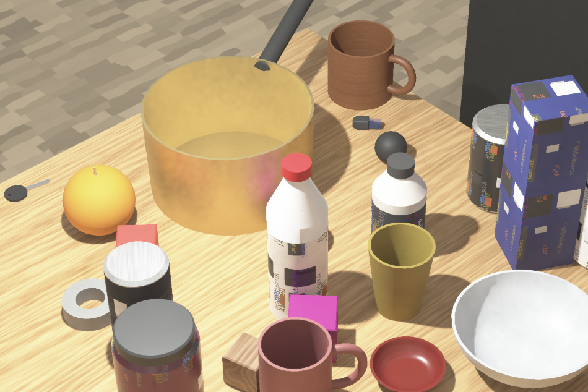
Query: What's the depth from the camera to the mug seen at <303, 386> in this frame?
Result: 1.31 m
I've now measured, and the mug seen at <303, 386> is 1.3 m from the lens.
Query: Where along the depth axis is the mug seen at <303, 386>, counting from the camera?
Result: 1.3 m
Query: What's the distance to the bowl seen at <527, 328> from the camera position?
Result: 1.44 m
